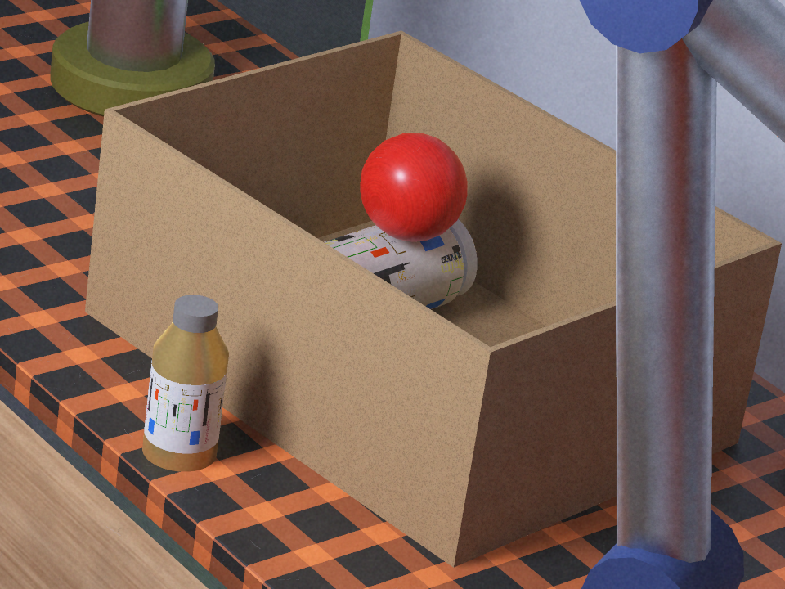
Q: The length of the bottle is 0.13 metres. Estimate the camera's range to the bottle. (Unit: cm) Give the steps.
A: Physical size = 13.0 cm (given)
Edges: (177, 471), (197, 295)
Size in the image = √((197 − 177)² + (471 − 295)²) = 177 px
Focal length ≈ 3070 px
Depth = focal length × physical size / size in the image = 3070 × 13.0 / 177 = 225.5 cm
